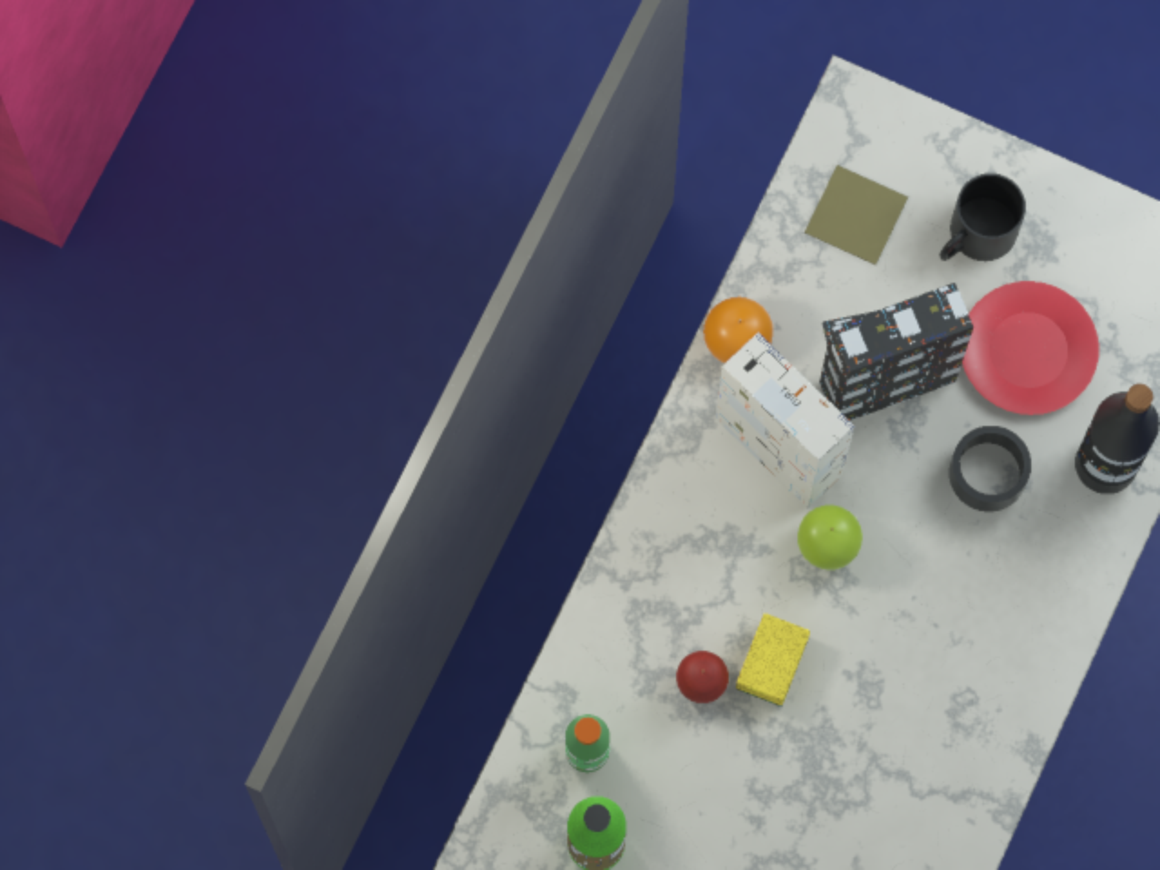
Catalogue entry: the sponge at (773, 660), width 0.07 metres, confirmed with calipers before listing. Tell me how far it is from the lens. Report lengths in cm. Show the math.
Physical size = 7.0 cm (given)
Opposite edges: (748, 650), (796, 668)
Size in pixels = sqrt((796 - 748)^2 + (668 - 650)^2) = 51 px
Focal length: about 4040 px
Depth = focal length * physical size / size in pixels = 4040 * 7.0 / 51 = 554.5 cm
